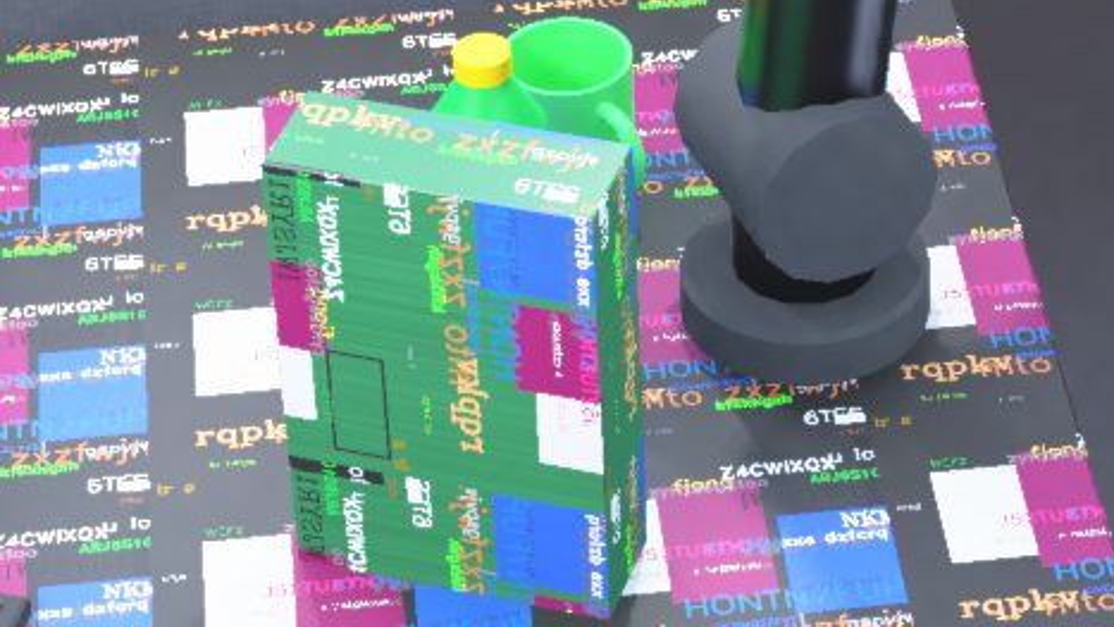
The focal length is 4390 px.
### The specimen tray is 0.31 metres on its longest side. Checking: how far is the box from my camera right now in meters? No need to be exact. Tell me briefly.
2.1 metres from the camera.

